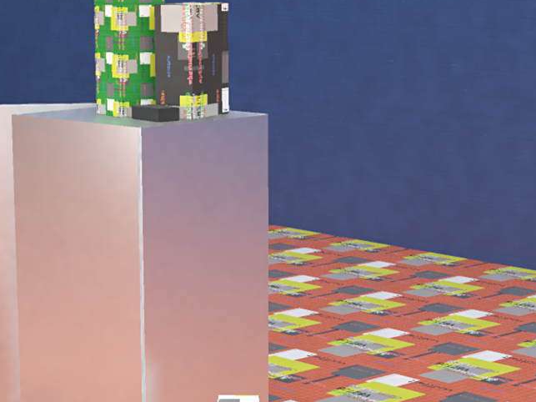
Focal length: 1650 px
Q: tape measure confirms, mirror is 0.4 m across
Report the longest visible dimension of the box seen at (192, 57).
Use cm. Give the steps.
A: Distance from the camera ≈ 223.3 cm
Edge pixels: (191, 2), (191, 118)
Span in pixels = 118 - 2 = 116 px
Actual span = distance from the camera · span in pixels / focal length = 223.3 · 116 / 1650 = 15.7 cm
